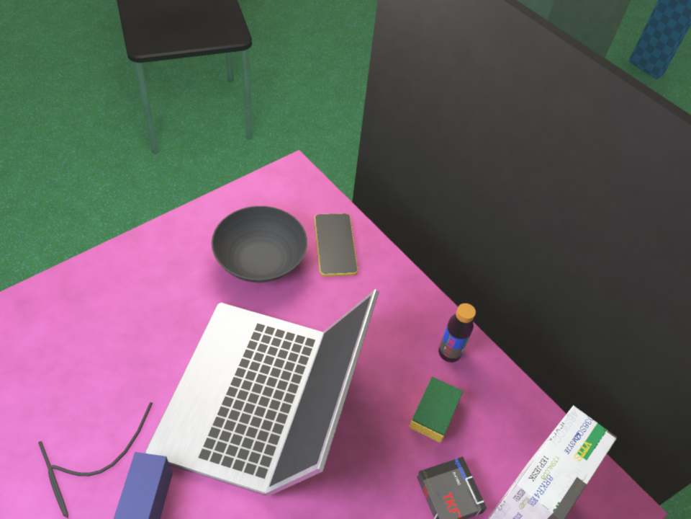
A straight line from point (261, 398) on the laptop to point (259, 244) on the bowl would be 339 millimetres long.
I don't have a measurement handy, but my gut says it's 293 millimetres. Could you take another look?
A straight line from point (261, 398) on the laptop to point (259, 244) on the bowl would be 339 millimetres long.
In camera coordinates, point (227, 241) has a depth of 1306 millimetres.
